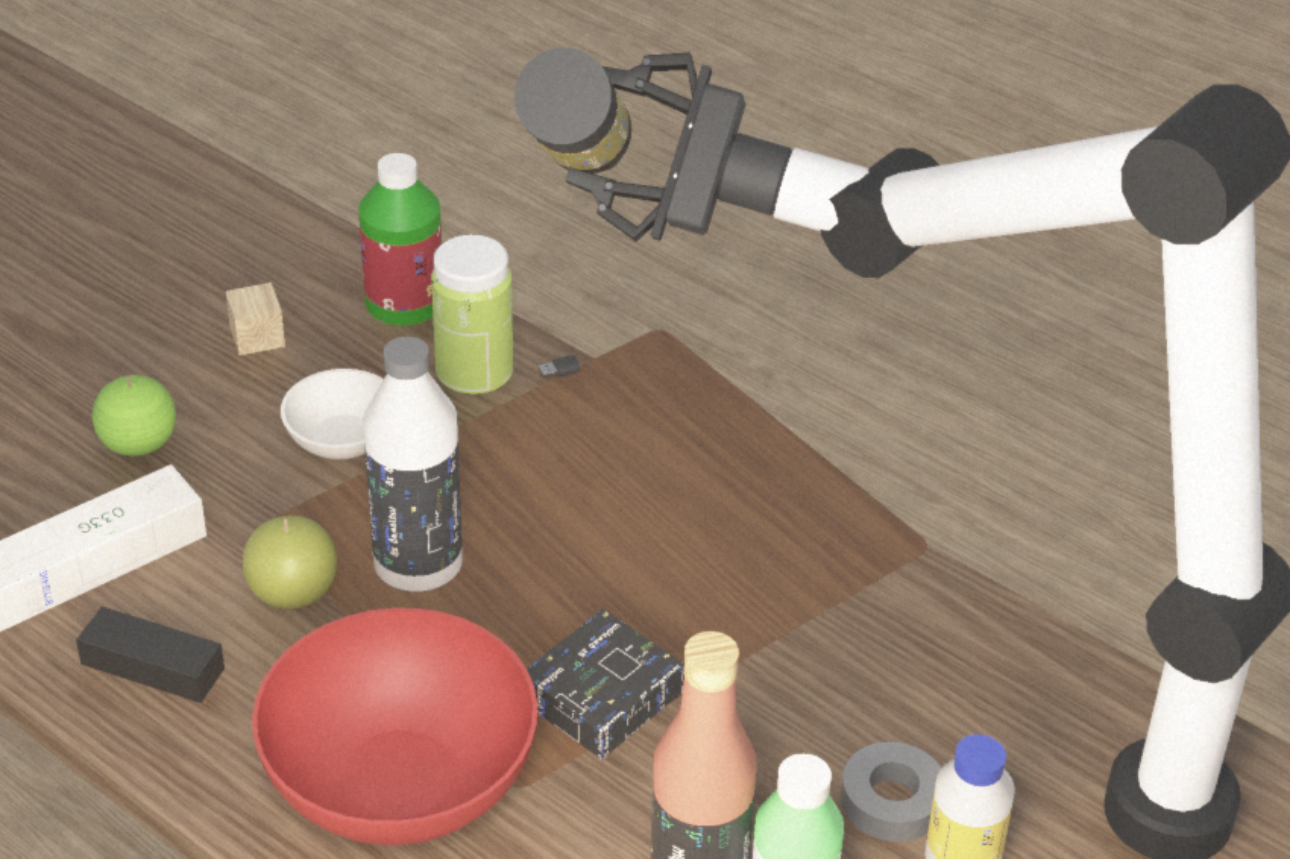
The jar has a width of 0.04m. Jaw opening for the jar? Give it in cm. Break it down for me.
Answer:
Actual size ≈ 4.0 cm (from the question)
So the width is 4.0 cm.
